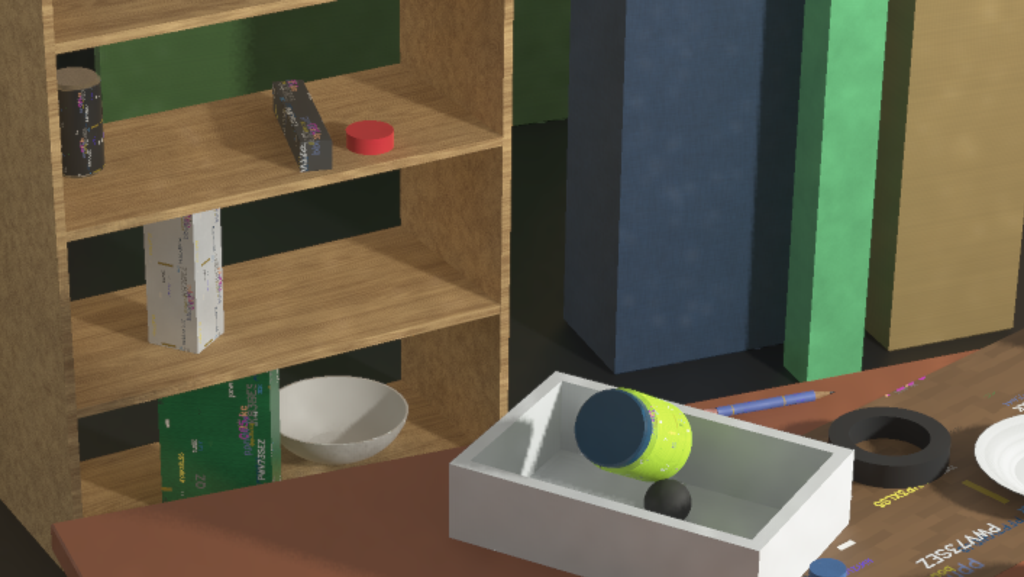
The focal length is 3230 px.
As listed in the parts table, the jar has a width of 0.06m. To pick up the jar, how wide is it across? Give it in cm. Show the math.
Physical size ≈ 6.0 cm (from the question)
No estimate is needed, so the answer is 6.0 cm.
